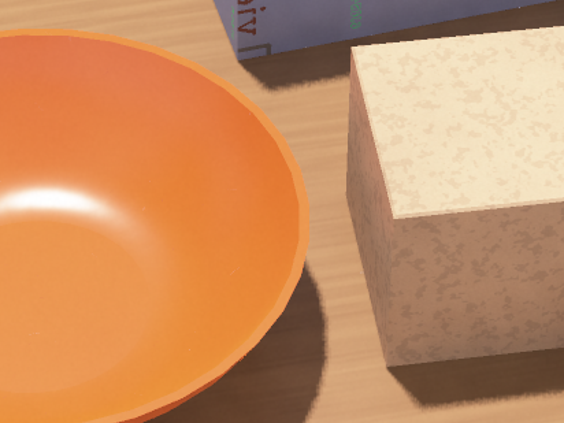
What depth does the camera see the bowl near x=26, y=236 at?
90.7 centimetres
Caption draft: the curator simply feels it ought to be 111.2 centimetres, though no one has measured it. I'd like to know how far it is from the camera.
90.7 centimetres
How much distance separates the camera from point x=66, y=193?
91.8 centimetres
